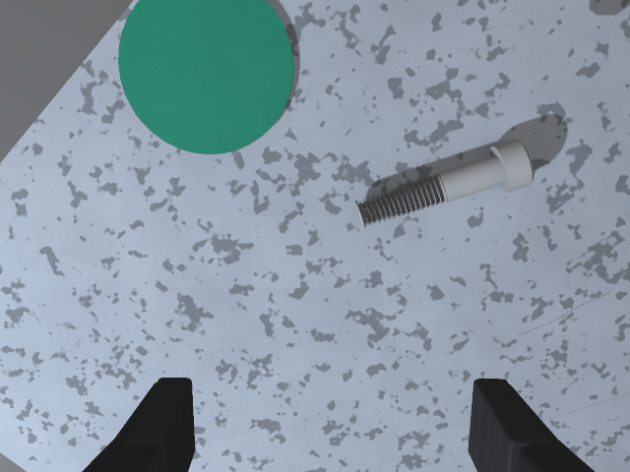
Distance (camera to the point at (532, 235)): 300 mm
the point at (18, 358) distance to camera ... 320 mm.
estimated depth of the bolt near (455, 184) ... 273 mm.
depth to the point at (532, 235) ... 300 mm.
